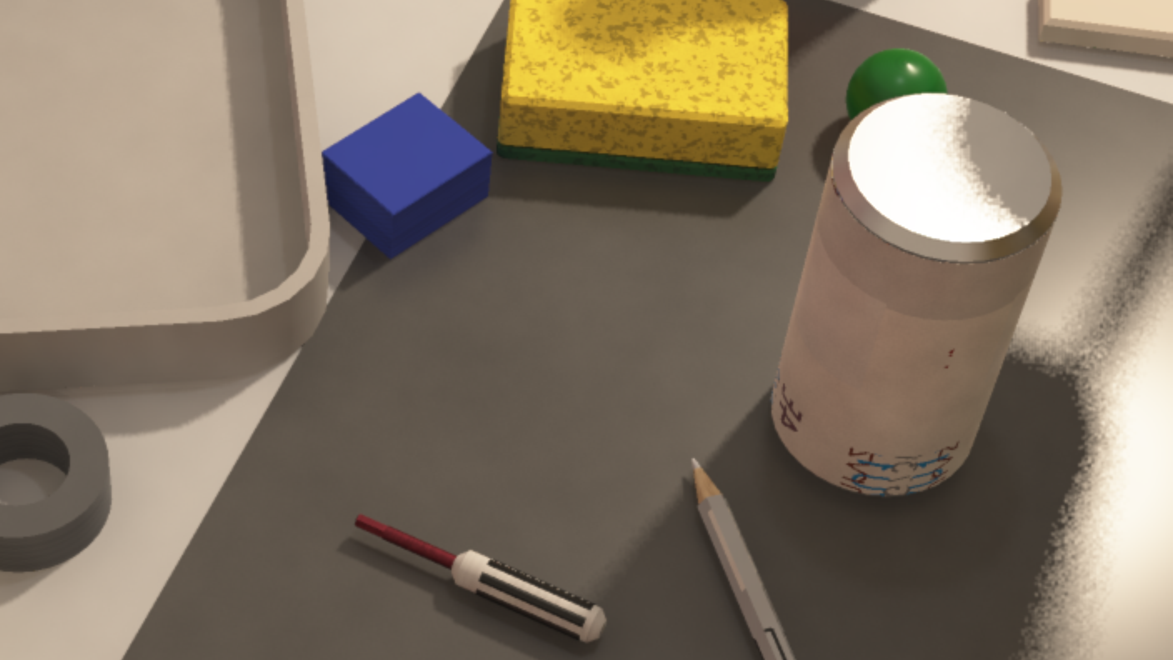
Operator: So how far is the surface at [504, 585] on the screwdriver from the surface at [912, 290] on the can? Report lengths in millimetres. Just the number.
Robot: 151
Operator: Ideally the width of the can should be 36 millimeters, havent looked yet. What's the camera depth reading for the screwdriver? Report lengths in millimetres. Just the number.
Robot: 762
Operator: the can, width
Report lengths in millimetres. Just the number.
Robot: 64
